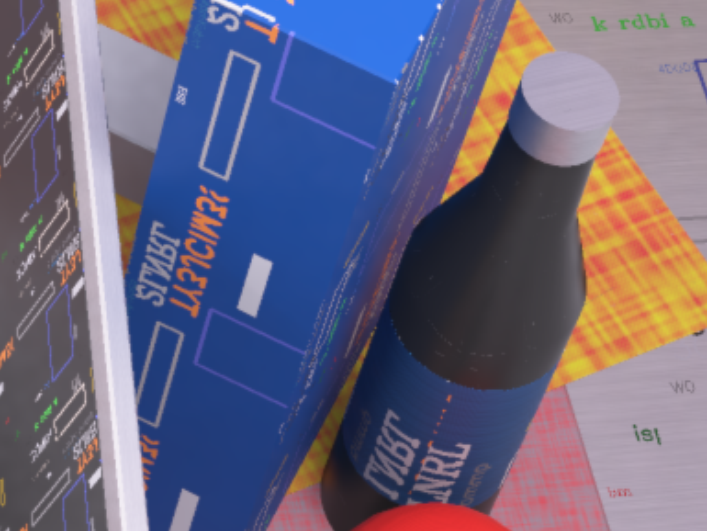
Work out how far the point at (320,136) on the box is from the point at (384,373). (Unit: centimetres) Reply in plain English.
Looks like 18.6 cm.
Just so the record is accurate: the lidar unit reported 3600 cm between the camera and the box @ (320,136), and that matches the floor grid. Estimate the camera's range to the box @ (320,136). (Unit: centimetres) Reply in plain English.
About 88 cm, going by the photo. Is 3600 cm a typo?
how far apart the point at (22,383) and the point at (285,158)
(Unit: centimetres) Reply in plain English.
~11.1 cm
